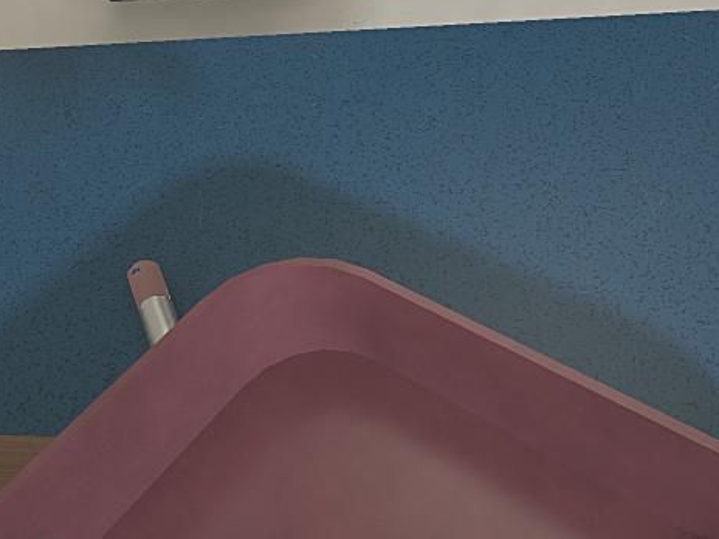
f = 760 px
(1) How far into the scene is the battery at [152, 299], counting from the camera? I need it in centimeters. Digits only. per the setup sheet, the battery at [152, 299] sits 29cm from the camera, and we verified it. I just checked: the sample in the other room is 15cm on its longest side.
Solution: 29
